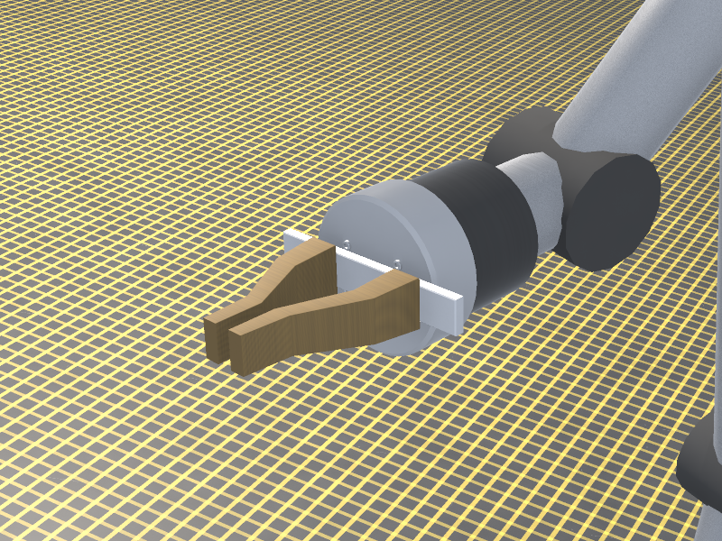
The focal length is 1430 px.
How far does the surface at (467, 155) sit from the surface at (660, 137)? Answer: 100.5 centimetres
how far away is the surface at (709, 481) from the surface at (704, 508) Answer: 3.6 centimetres
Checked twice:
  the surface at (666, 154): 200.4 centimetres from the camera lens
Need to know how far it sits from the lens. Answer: 200.4 centimetres
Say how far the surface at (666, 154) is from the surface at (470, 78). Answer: 35.5 centimetres
